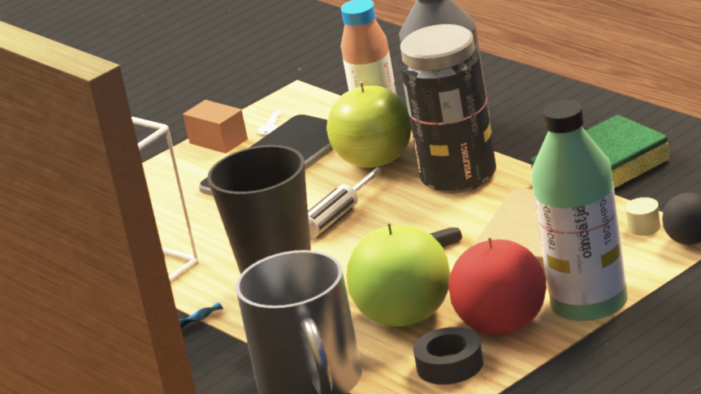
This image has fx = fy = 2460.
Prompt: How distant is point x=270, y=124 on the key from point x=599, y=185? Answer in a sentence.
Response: That's roughly 1.7 feet.

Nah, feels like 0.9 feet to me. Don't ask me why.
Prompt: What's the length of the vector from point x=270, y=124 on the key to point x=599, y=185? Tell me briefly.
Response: Approximately 1.7 feet.

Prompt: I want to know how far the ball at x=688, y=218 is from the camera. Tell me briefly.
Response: About 6.6 feet from the camera.

